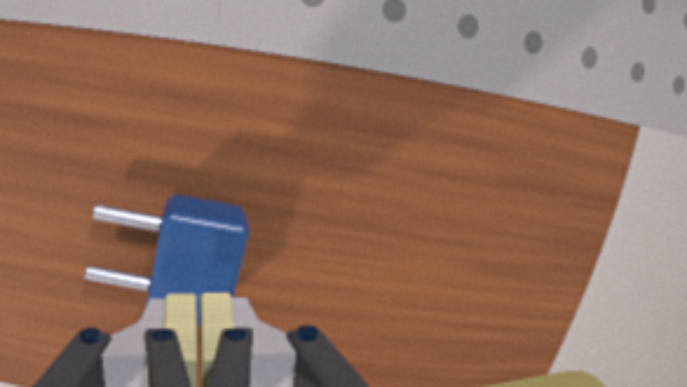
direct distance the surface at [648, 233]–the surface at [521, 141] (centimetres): 111.1
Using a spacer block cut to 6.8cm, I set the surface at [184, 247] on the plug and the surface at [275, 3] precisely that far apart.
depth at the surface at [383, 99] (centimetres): 15.9
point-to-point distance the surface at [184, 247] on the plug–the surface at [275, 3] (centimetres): 6.8
